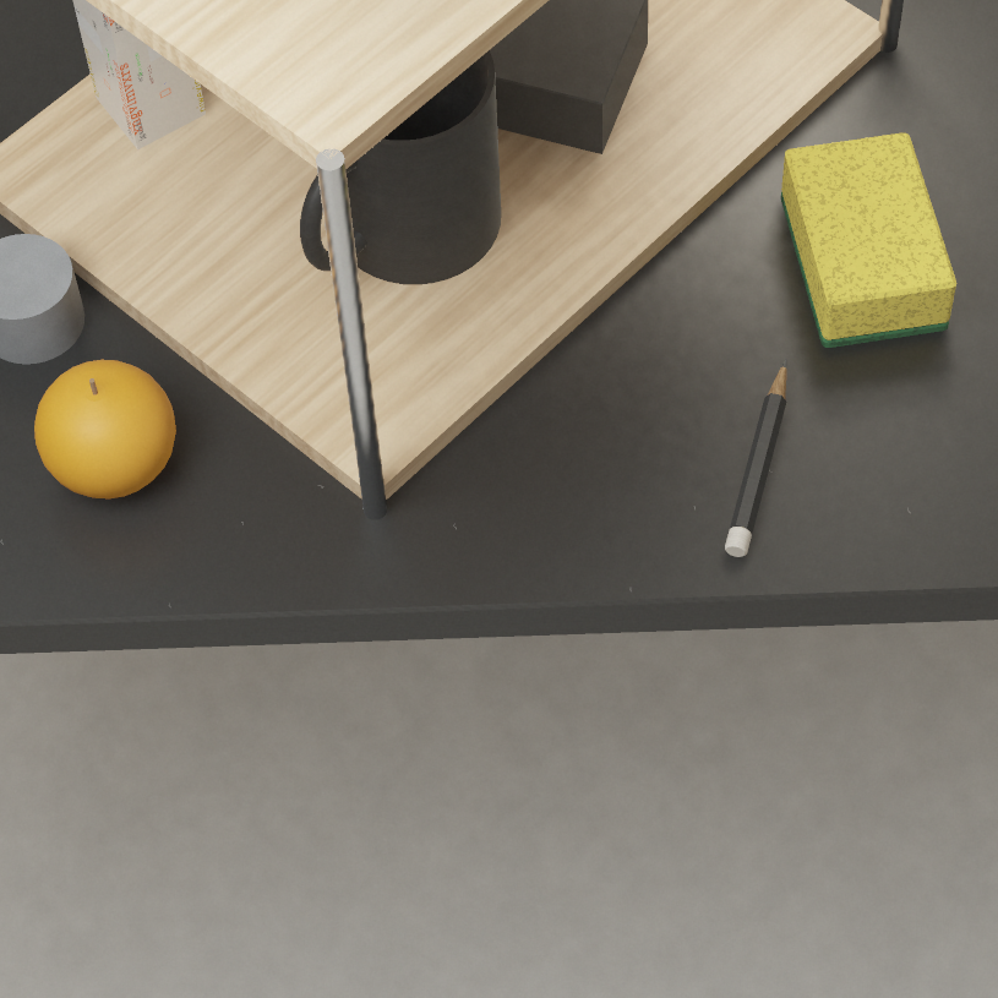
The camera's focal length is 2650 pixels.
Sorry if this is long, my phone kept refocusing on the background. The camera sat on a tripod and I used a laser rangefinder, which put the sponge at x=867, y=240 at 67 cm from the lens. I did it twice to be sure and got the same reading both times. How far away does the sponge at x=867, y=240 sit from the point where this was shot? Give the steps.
Distance from the camera ~ 67.0 cm (from the question)
No estimate is needed, so the answer is 67.0 cm.
